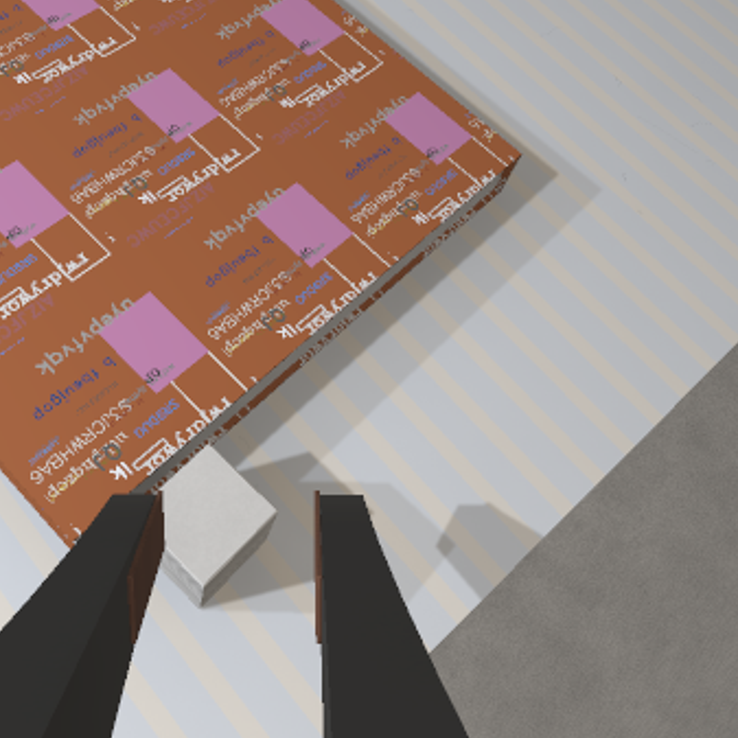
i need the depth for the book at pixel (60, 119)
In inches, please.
Around 9.1in.
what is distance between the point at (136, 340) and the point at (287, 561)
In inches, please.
Around 2.6in.
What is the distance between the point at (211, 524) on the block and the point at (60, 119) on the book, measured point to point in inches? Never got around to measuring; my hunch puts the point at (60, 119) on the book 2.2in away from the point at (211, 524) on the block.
Around 4.9in.
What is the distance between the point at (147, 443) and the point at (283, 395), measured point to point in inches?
Around 1.8in.
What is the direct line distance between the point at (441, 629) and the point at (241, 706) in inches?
Around 2in.
